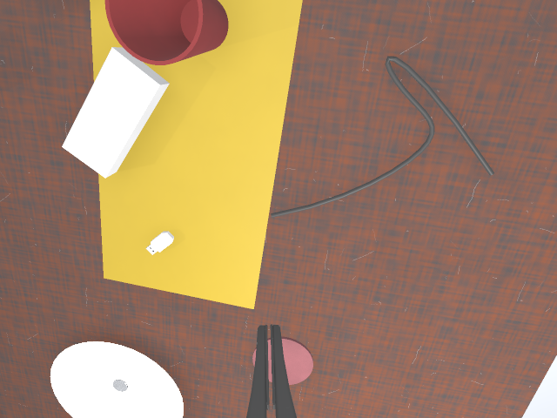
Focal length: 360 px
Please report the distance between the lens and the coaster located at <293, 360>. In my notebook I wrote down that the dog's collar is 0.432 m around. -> 0.511 m
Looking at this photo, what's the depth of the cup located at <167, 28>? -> 0.335 m
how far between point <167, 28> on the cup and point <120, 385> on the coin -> 0.525 m
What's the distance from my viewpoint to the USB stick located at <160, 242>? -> 0.457 m
